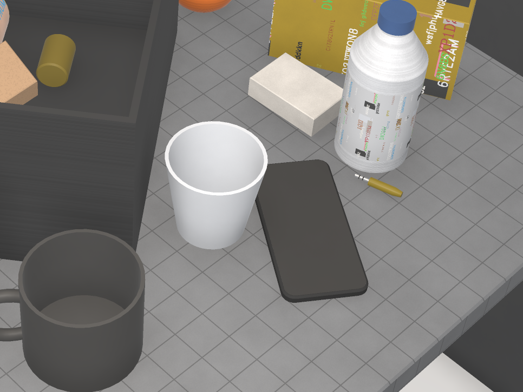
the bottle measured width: 64 millimeters.
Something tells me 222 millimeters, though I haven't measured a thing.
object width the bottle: 64 millimeters.
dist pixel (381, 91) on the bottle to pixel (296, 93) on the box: 118 millimeters.
